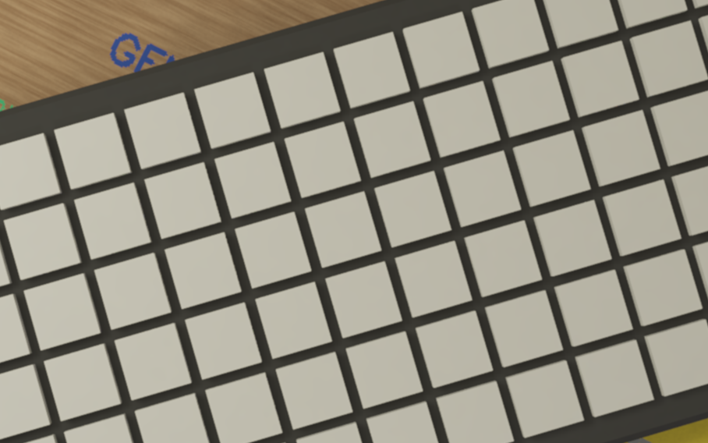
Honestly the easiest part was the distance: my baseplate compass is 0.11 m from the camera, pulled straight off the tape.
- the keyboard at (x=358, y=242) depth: 0.397 m
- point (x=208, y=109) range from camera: 0.396 m
